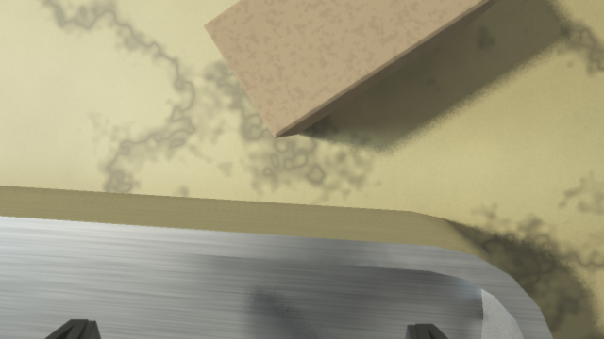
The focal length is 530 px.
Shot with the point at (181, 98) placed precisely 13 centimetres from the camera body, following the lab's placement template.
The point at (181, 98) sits 13 centimetres from the camera.
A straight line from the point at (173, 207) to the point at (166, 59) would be 3.8 centimetres long.
